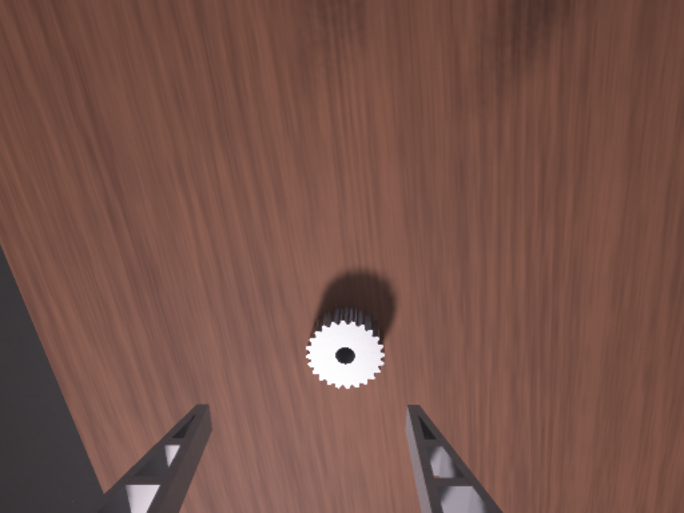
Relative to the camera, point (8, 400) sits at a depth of 136.2 cm.
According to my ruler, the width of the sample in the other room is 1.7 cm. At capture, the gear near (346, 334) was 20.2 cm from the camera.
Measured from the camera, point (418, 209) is 19.6 cm away.
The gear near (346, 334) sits 20.2 cm from the camera.
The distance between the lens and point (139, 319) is 22.5 cm.
